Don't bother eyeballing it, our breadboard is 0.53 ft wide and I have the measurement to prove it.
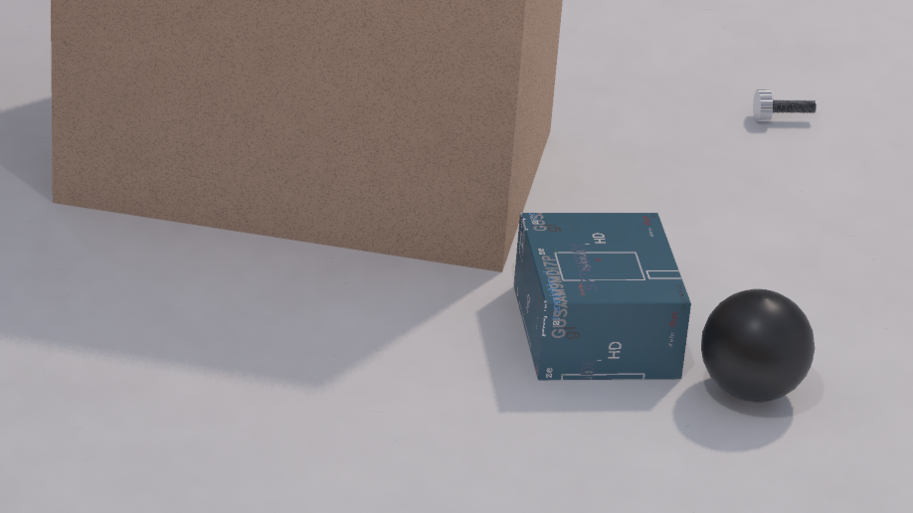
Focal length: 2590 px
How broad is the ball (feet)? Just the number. 0.2
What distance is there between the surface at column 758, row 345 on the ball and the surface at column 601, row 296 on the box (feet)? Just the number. 0.3
